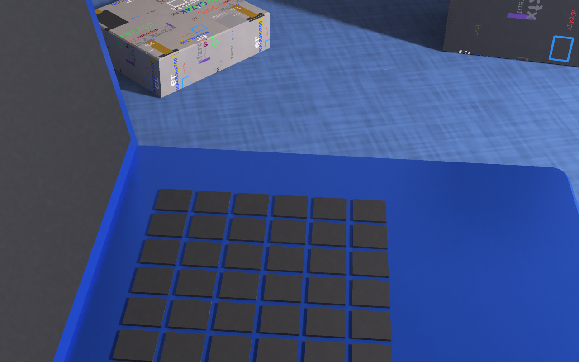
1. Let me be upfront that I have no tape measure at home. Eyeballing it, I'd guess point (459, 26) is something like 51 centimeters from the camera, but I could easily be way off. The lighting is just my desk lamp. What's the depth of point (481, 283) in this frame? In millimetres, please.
402 millimetres.
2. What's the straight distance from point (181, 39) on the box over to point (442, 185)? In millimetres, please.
187 millimetres
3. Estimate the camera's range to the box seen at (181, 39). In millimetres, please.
Depth: 545 millimetres.
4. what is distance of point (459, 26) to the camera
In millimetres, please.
Estimated at 581 millimetres.
